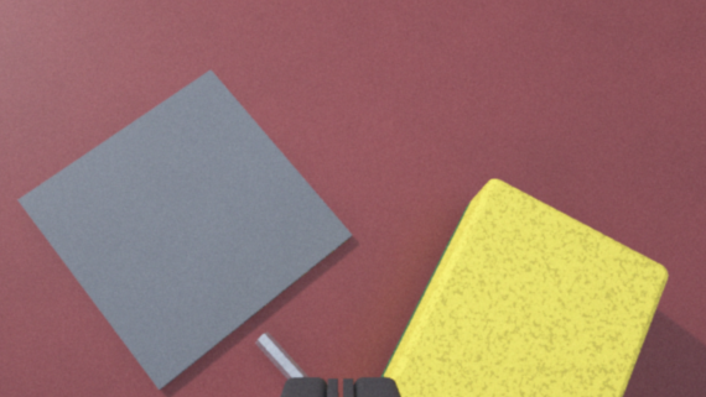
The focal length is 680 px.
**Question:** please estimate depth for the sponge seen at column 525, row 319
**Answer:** Roughly 7.9 in.

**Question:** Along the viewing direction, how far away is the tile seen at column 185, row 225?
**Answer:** Roughly 8.9 in.

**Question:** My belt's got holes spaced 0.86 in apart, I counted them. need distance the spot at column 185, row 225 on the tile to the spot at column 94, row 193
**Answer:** Roughly 1.3 in.

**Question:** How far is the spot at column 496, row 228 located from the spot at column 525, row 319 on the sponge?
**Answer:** Roughly 1.1 in.

